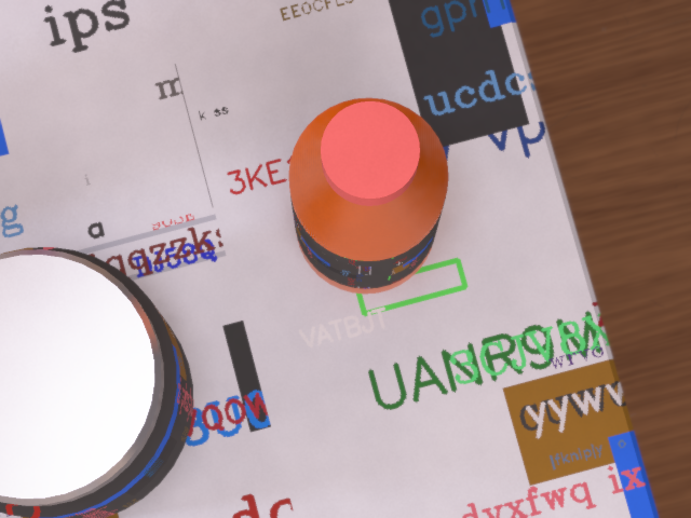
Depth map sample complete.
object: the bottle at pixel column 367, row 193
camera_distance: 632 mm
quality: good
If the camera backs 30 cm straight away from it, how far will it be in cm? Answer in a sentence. It works out to 93.2 cm.
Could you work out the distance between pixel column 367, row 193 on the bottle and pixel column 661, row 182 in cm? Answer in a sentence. A straight line from pixel column 367, row 193 on the bottle to pixel column 661, row 182 would be 98.2 cm long.
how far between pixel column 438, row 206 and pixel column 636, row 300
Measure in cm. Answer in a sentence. The Euclidean distance from pixel column 438, row 206 to pixel column 636, row 300 measures 92.1 cm.
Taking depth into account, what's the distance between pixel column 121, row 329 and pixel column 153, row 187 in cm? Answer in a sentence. A straight line from pixel column 121, row 329 to pixel column 153, row 187 would be 12.1 cm long.
